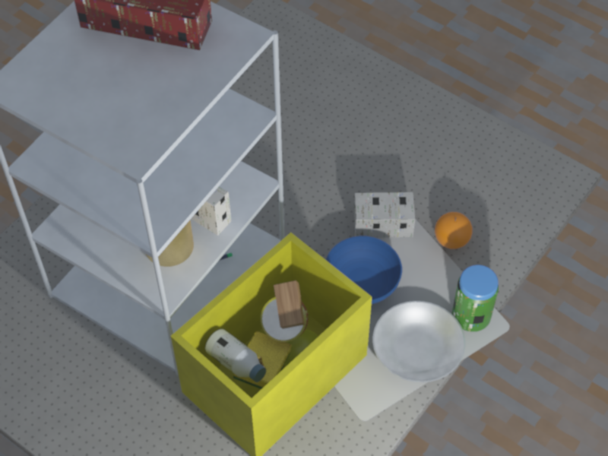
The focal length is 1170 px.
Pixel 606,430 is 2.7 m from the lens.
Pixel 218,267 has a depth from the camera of 2.1 m.
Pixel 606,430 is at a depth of 2.7 m.
